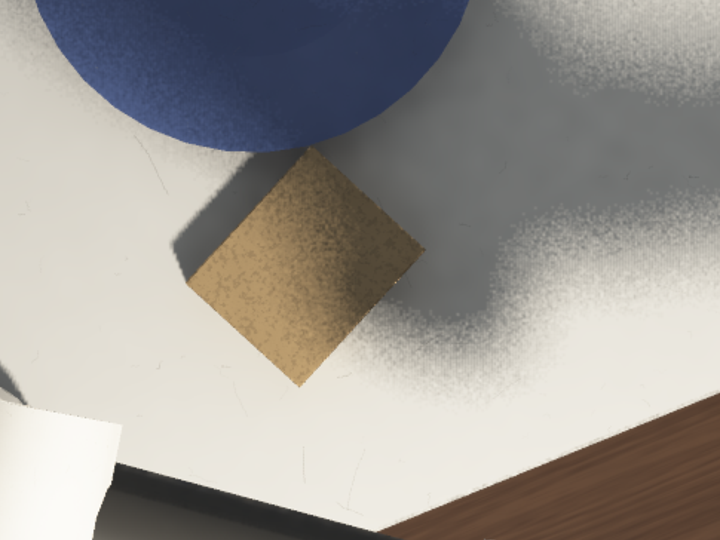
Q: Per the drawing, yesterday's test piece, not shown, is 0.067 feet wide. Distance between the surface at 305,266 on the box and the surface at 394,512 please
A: Roughly 0.4 feet
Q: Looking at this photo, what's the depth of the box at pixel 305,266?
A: Roughly 6.5 feet
